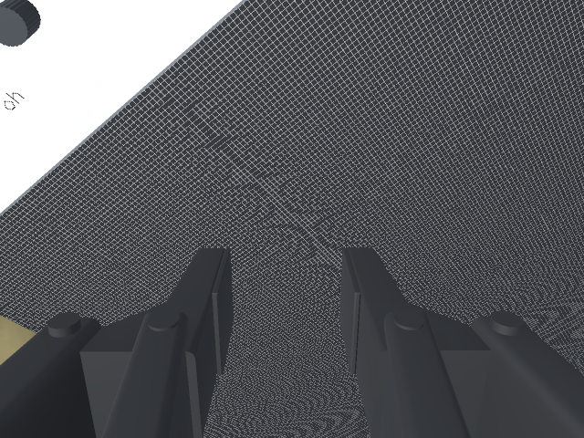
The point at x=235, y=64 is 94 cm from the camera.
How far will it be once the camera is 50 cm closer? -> 44 cm
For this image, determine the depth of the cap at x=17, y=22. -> 23 cm
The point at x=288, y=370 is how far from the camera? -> 159 cm
